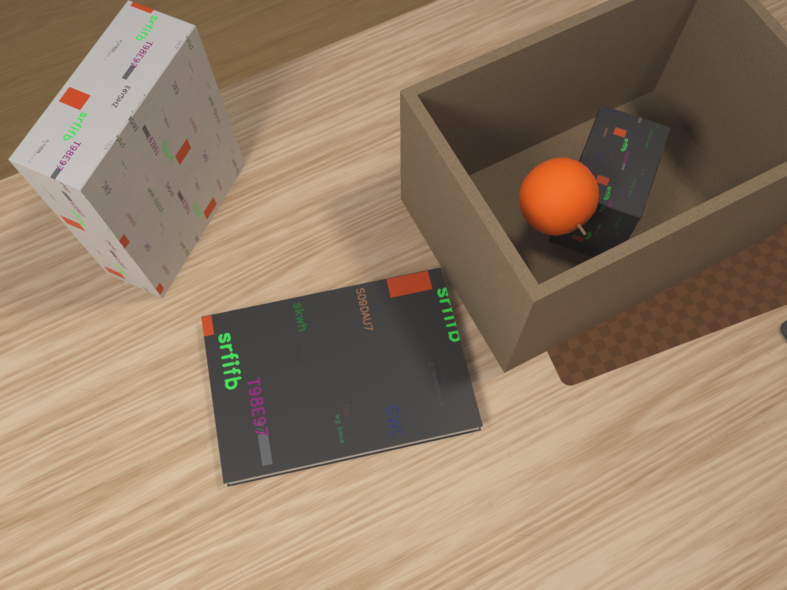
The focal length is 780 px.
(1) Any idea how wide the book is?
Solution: 15.3 cm
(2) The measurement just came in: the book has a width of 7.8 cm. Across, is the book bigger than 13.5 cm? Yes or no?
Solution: no
